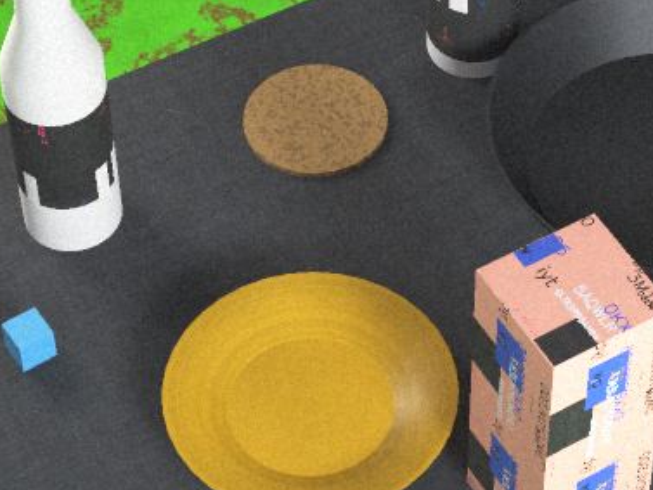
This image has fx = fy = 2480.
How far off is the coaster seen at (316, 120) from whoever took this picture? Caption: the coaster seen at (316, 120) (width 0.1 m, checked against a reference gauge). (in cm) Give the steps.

Physical size = 10.0 cm (your figure)
Edges: (243, 120), (387, 120)
Size in pixels = 387 − 243 = 144 px
Distance from the camera = focal length × physical size / size in pixels = 2480 × 10.0 / 144 = 172.2 cm
